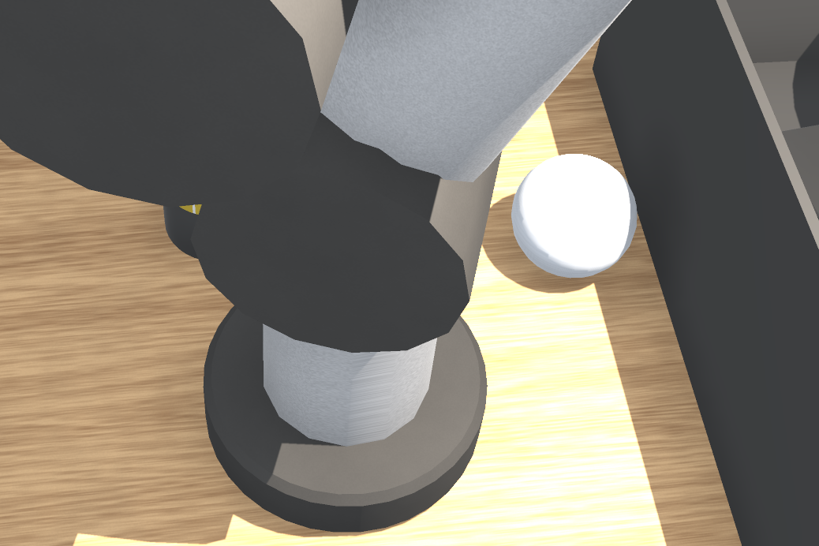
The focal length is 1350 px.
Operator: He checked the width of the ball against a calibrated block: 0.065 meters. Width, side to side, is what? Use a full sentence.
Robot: In reality, the ball is 0.065 meters wide.
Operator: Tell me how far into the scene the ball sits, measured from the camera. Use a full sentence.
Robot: In camera coordinates, the ball has a depth of 0.692 meters.
